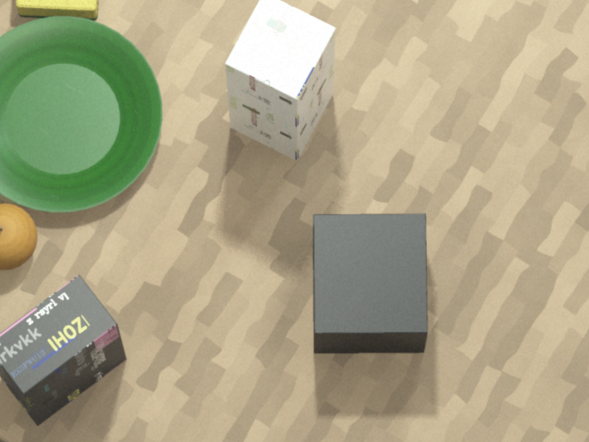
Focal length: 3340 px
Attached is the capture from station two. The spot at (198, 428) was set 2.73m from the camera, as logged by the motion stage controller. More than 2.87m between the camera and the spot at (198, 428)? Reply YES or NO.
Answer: NO
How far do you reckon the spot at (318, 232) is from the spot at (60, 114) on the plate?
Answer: about 0.26m
